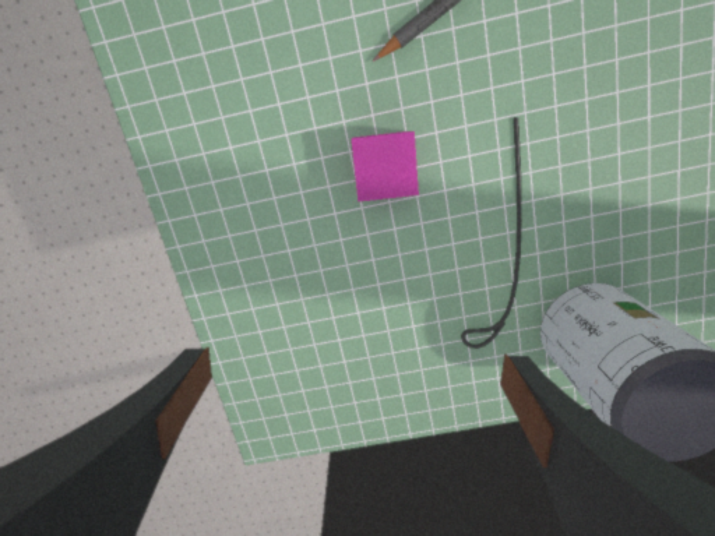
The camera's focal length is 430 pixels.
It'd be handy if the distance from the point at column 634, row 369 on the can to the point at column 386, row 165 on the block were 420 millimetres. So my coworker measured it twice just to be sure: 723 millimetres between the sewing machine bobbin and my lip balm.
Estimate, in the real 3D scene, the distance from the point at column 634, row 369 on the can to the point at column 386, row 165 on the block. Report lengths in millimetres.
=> 182
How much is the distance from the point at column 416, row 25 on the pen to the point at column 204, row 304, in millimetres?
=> 251
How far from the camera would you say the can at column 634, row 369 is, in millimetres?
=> 234
